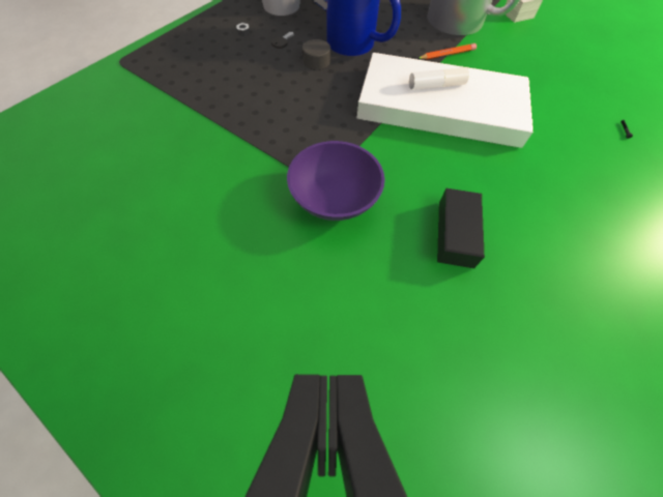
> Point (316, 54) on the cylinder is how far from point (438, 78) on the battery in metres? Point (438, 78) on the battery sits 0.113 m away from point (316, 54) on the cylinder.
0.113 m
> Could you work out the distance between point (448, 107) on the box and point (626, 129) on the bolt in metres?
about 0.158 m
